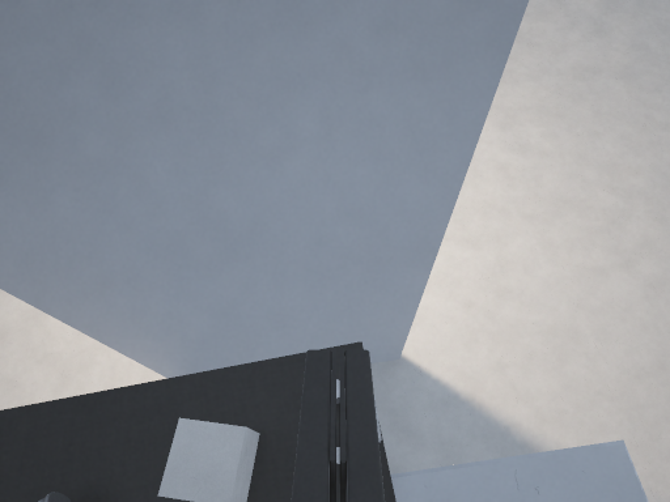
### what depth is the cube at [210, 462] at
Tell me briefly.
About 0.211 m from the camera.

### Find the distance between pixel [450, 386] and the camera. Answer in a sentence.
It's about 1.147 m away.

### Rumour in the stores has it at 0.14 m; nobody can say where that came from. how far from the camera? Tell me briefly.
1.147 m.

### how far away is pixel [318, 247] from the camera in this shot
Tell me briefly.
Roughly 0.568 m.

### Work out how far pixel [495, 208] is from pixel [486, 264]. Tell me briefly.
Straight line: 0.208 m.

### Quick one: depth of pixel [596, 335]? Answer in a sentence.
Pixel [596, 335] sits about 1.193 m away.

